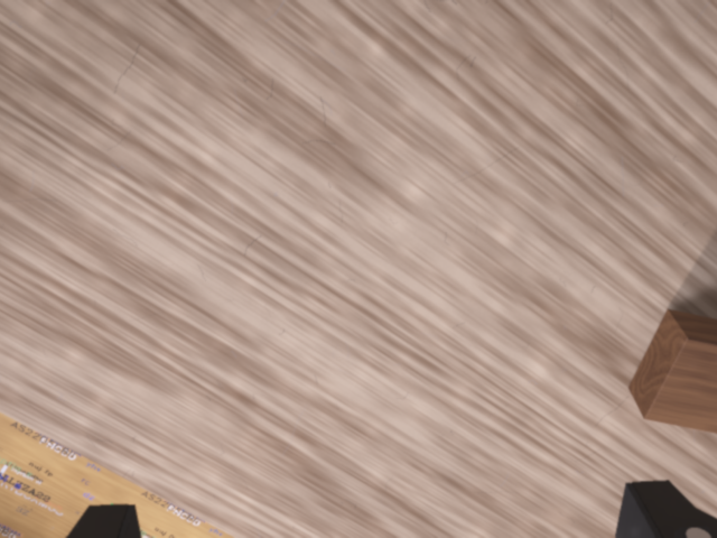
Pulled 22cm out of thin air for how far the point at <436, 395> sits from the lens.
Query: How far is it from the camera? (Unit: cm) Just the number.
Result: 30
